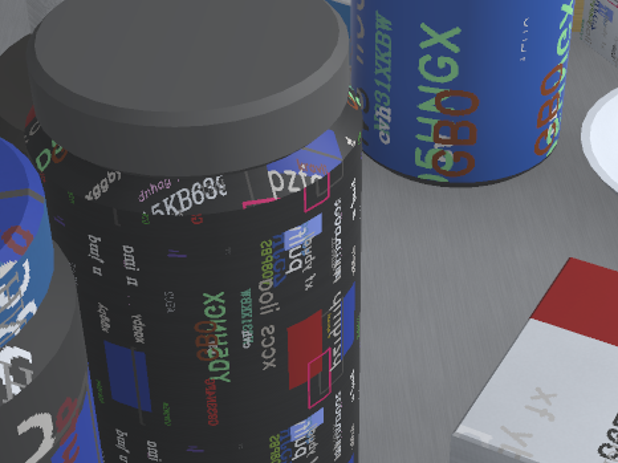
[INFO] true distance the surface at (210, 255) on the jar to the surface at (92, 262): 26 millimeters
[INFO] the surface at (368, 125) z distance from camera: 467 millimeters
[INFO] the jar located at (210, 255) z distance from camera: 268 millimeters
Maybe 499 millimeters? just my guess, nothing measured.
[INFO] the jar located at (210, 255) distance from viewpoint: 268 millimeters
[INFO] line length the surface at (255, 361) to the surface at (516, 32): 184 millimeters
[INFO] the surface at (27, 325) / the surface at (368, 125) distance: 275 millimeters
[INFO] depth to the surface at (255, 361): 287 millimeters
